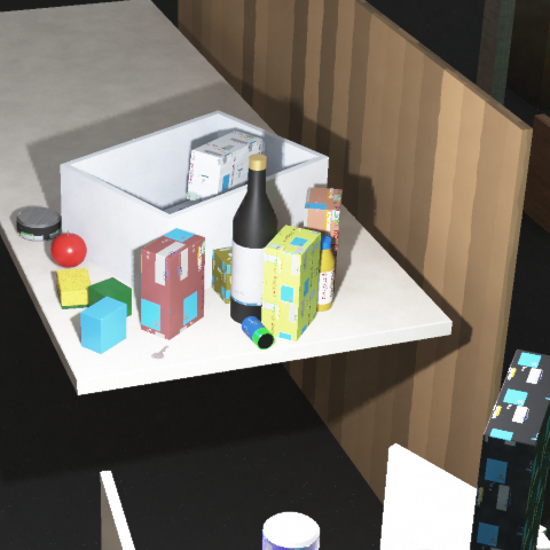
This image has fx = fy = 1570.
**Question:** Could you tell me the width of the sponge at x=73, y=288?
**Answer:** It measures about 0.05m.

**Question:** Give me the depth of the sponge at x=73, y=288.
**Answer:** I'd say 2.75m.

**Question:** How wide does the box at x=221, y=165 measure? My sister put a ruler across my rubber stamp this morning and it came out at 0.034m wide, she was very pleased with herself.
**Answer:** Roughly 0.1m.

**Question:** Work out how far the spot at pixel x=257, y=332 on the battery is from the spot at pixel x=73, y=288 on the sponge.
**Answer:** Straight line: 0.35m.

